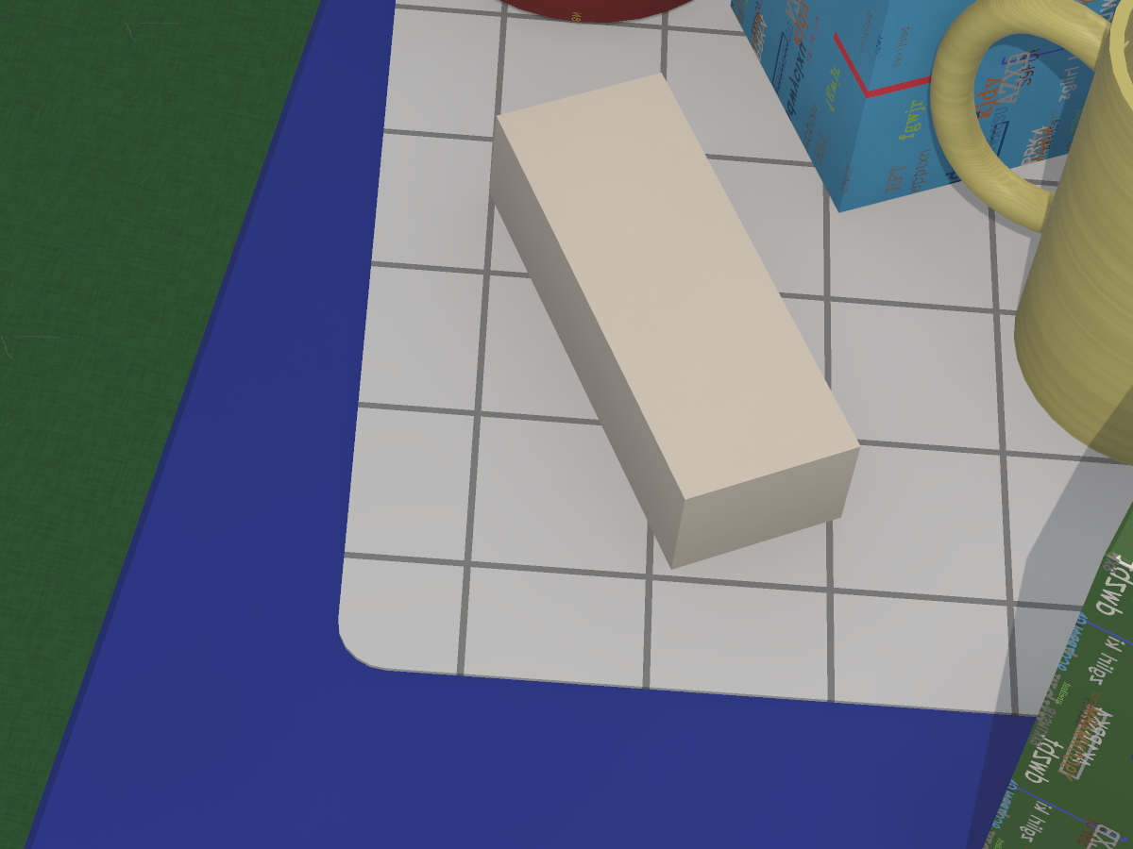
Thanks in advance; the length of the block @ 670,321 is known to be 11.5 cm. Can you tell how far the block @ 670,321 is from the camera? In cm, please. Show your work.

Physical size = 11.5 cm, as given
Opposite edges: (567, 97), (779, 536)
Size in pixels = sqrt((779 - 567)**2 + (536 - 97)**2) = 488 px
Focal length ~ 3140 px
Depth = focal length * physical size / size in pixels = 3140 * 11.5 / 488 = 74.0 cm
